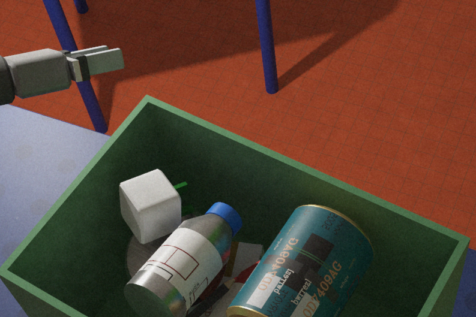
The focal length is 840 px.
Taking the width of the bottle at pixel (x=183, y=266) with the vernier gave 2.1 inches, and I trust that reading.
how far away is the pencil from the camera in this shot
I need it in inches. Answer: 30.4 inches
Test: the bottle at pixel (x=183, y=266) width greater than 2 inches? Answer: yes
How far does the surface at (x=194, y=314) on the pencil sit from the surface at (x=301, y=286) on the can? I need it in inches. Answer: 5 inches
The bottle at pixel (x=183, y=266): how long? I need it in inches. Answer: 5.1 inches
